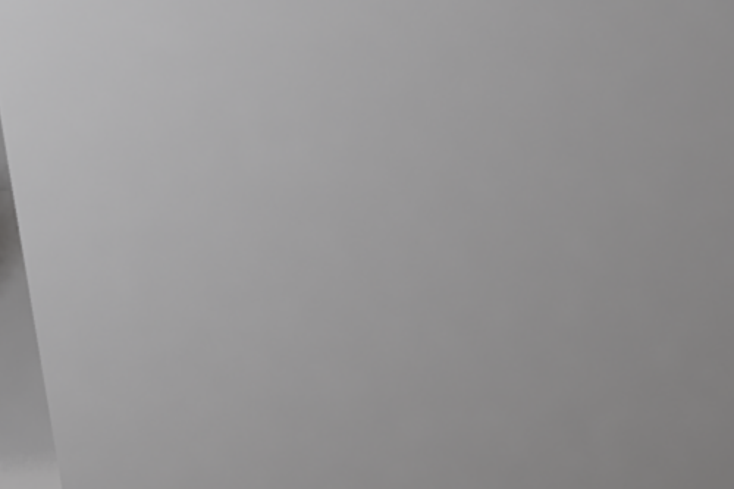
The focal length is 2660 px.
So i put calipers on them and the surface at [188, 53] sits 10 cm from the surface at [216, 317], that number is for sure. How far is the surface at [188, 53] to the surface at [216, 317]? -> 10 cm
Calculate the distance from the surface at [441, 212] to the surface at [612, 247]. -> 5.9 cm
